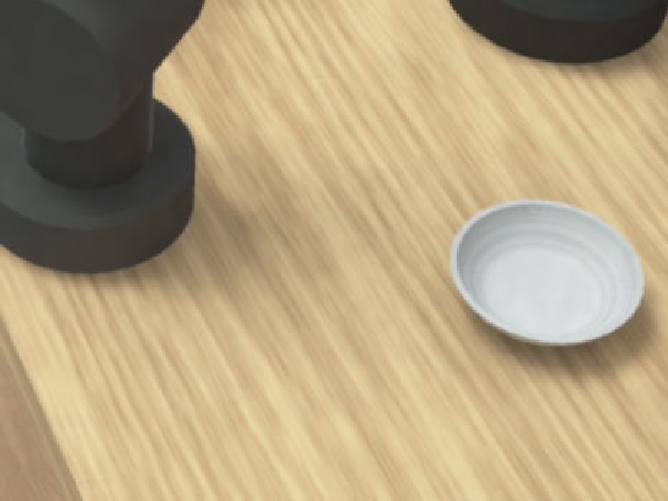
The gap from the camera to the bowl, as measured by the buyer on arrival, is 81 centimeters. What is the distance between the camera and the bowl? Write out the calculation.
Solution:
Depth ≈ 81.0 cm (as stated)
So the depth is 81.0 cm.
